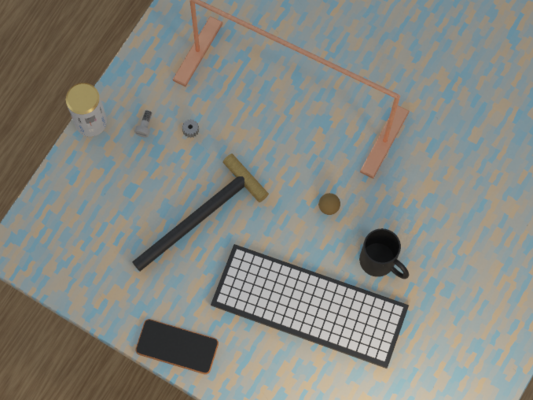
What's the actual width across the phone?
0.2ft, roughly.
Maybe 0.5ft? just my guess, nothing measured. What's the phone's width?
About 0.2ft.
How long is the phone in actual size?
It measures roughly 0.5ft.
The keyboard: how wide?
My estimate is 0.4ft.
